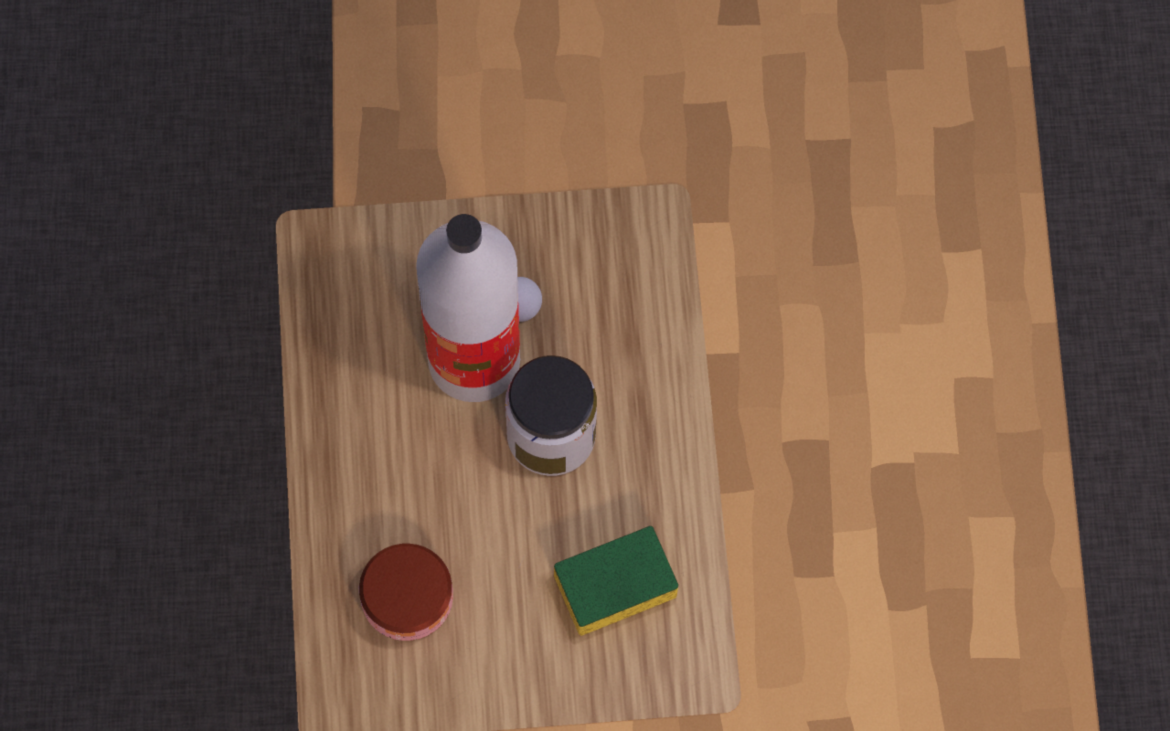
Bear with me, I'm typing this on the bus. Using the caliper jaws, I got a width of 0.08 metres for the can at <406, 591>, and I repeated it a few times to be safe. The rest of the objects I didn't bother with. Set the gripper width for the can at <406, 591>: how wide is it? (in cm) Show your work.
Actual size = 8.0 cm (from the question)
No estimate is needed, so the answer is 8.0 cm.
